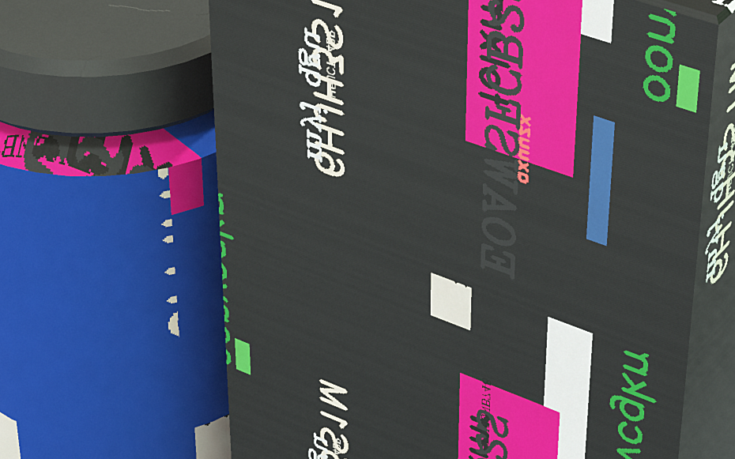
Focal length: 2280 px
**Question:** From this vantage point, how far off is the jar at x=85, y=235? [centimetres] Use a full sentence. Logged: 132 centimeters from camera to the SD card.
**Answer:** Relative to the camera, the jar at x=85, y=235 sits at a depth of 39.6 centimeters.

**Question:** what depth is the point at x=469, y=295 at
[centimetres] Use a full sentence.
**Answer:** The camera depth at the point at x=469, y=295 is 35.6 centimeters.

